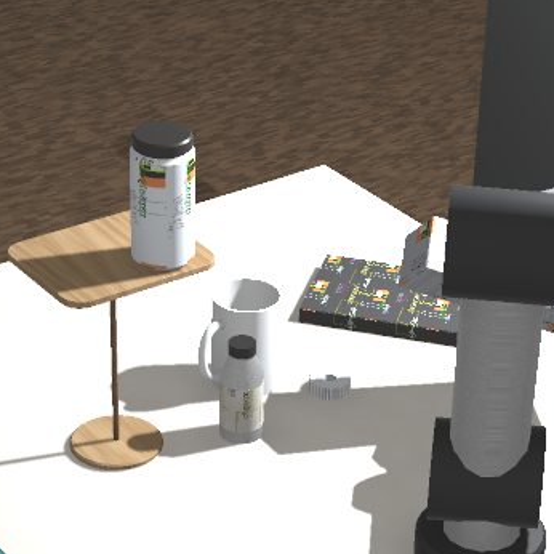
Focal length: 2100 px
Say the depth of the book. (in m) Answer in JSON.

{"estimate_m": 2.52}

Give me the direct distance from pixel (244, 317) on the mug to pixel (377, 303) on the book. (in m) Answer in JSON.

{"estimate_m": 0.26}

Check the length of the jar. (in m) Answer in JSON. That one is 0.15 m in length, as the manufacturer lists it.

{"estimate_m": 0.15}

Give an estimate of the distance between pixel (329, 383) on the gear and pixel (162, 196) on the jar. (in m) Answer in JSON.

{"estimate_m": 0.39}

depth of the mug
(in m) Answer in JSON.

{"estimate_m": 2.34}

